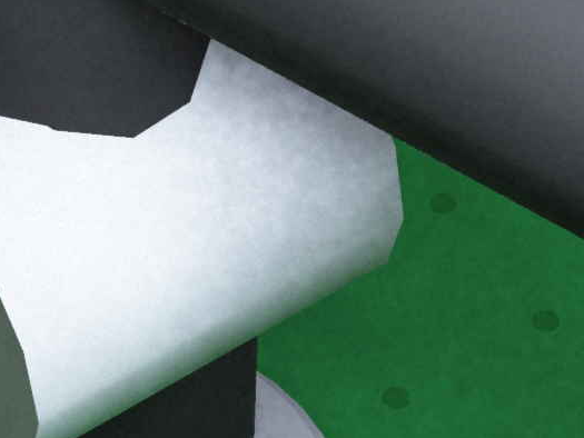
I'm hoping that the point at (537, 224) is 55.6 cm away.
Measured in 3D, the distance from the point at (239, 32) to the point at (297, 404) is 24.5 cm.
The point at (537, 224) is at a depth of 113.7 cm.
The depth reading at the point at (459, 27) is 80 cm.
